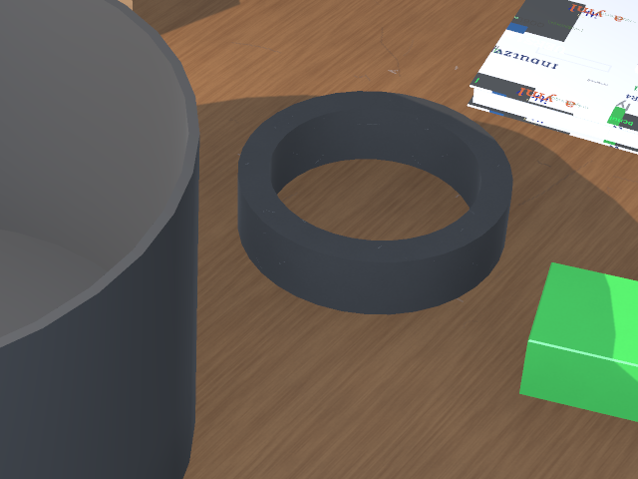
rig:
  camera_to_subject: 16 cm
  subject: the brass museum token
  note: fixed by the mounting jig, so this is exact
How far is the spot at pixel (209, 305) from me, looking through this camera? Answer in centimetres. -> approx. 56.3cm
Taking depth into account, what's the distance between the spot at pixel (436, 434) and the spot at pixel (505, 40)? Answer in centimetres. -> approx. 21.5cm
